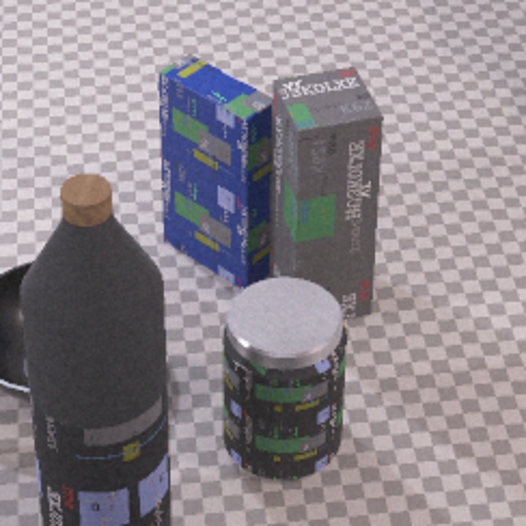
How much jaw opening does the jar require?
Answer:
8.4 cm
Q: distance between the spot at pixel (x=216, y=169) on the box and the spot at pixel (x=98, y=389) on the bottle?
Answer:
32.6 cm
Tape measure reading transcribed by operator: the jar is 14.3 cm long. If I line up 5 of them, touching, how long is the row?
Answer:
71.5 cm
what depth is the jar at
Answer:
118.9 cm
